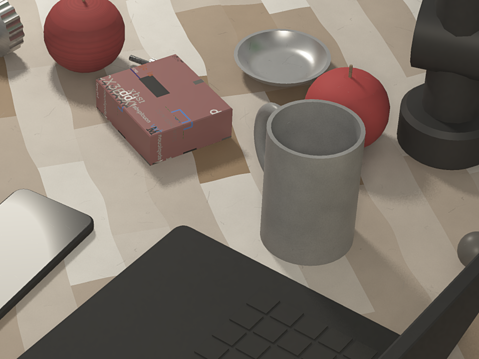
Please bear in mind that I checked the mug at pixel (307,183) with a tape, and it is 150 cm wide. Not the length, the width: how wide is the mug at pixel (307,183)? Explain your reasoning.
150 cm can't be right, so I'll go by the picture.
Depth ≈ 105.1 cm
Endpoints: (263, 182), (359, 182)
Span in pixels = 359 - 263 = 96 px
Focal length ≈ 1550 px
Real span = depth × span in pixels / focal length = 105.1 × 96 / 1550 = 6.5 cm
